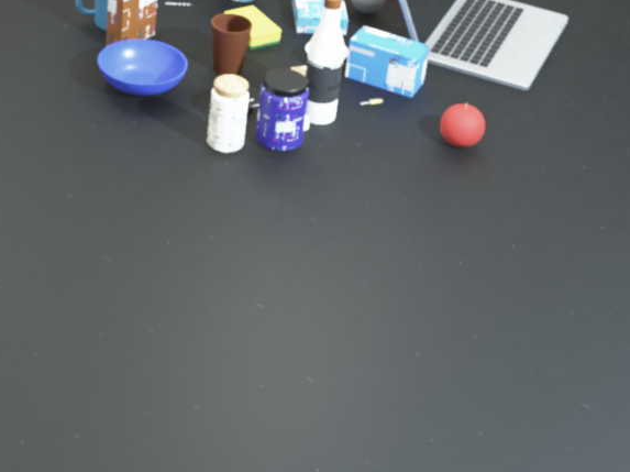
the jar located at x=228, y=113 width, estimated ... 0.06 metres
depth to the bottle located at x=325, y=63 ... 2.79 metres
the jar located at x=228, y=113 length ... 0.13 metres
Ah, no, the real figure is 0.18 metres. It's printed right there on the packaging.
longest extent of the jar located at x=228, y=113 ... 0.18 metres
